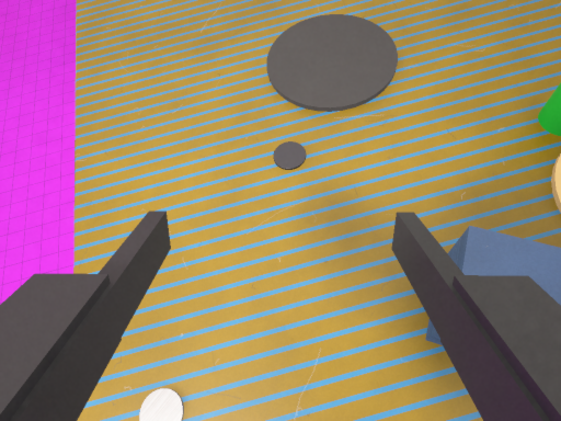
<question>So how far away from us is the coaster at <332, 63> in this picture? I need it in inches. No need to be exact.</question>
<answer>11 inches</answer>
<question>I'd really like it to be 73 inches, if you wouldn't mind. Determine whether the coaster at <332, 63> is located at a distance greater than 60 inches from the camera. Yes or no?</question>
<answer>No</answer>
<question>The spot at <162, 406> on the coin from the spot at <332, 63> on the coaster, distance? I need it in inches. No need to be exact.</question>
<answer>10 inches</answer>
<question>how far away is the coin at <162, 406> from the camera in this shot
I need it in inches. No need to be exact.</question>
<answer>8 inches</answer>
